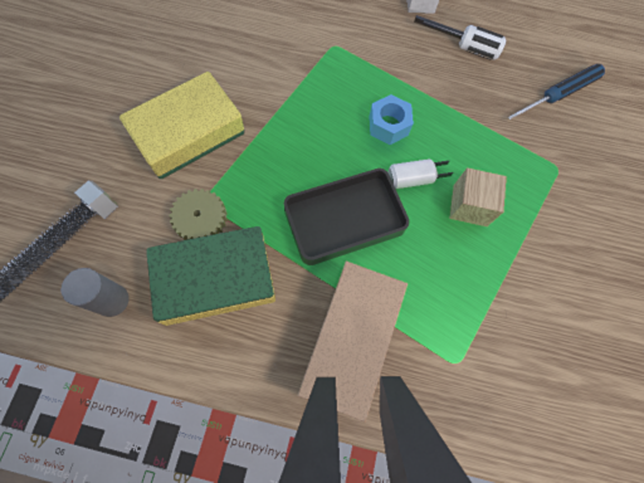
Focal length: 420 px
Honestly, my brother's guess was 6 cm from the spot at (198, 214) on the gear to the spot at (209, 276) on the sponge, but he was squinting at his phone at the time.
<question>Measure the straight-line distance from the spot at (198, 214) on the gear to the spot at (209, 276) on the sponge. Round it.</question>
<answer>7 cm.</answer>
